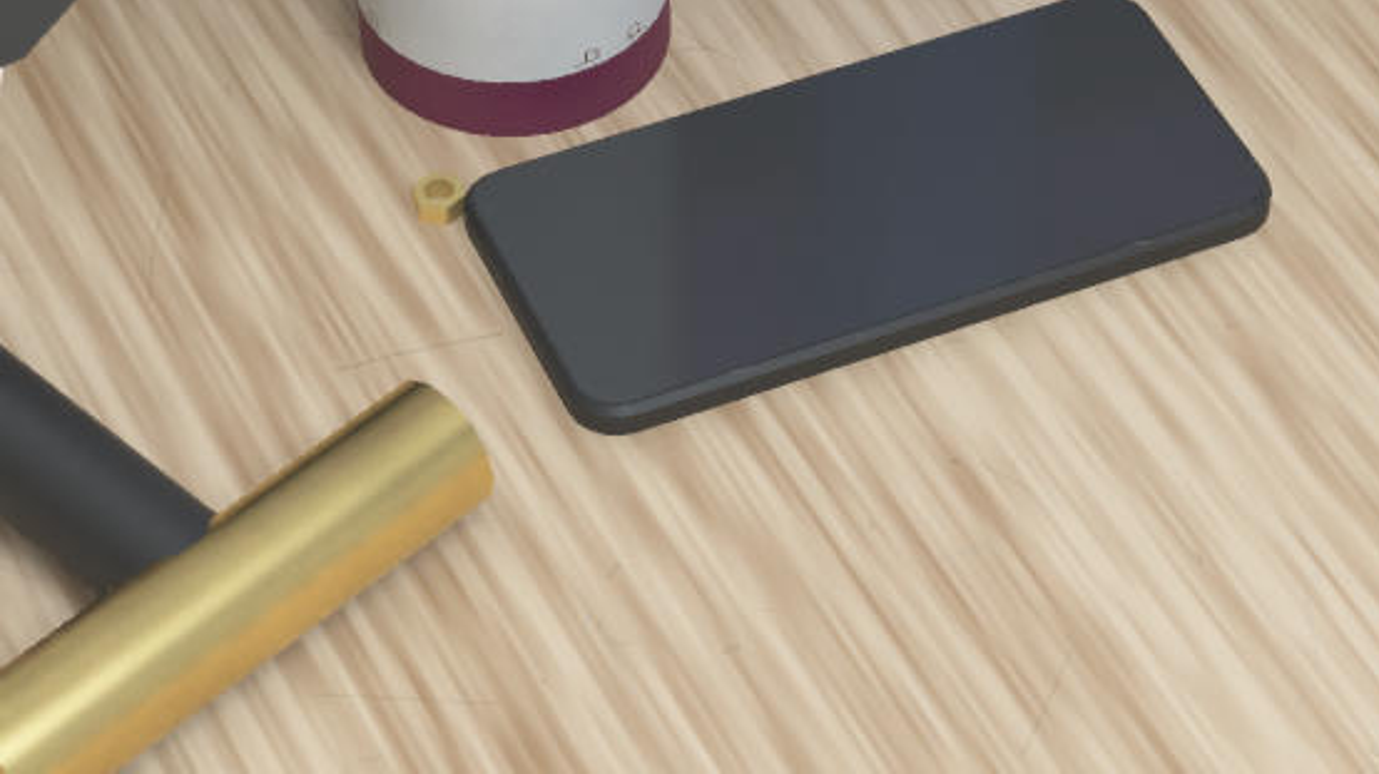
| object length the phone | 15 cm |
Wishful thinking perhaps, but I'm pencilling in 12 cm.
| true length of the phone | 15 cm |
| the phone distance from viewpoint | 94 cm |
